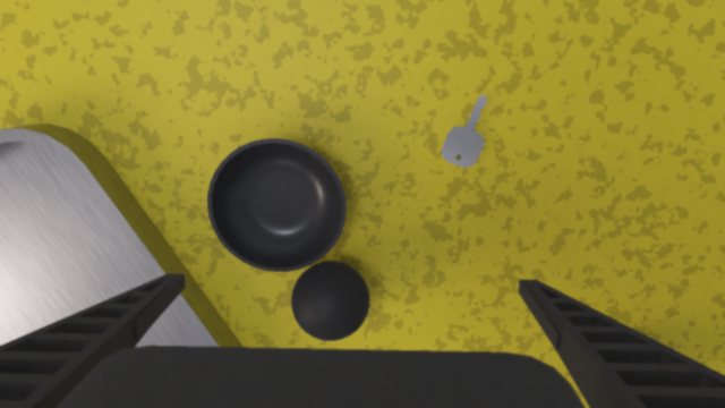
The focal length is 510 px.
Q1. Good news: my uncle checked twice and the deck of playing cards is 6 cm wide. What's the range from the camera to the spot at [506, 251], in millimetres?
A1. The camera is 375 mm from the spot at [506, 251].

